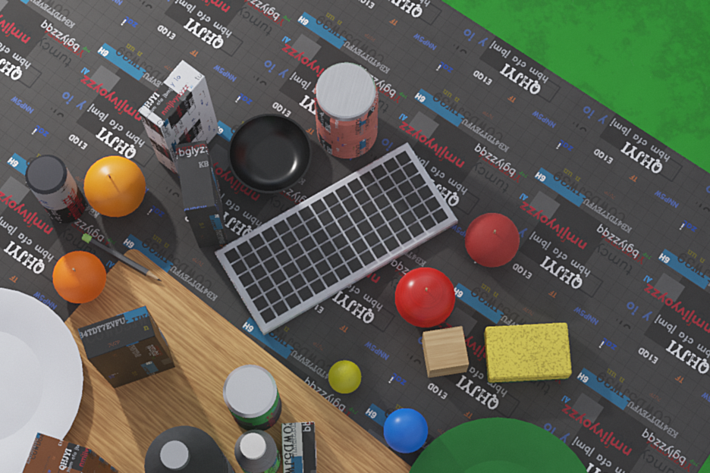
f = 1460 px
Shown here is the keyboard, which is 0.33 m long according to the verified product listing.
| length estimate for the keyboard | 0.33 m |
